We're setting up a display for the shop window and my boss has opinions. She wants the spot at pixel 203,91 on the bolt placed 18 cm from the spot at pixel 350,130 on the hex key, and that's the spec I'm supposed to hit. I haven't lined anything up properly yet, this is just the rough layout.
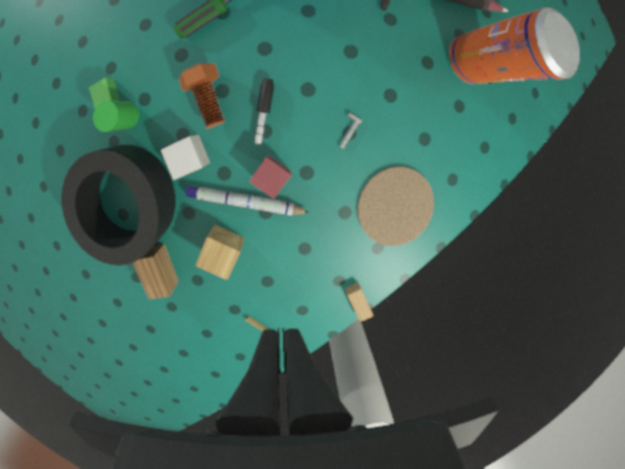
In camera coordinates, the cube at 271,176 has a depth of 25.2 cm.
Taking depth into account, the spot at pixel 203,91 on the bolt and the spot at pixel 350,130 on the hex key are 13.8 cm apart.
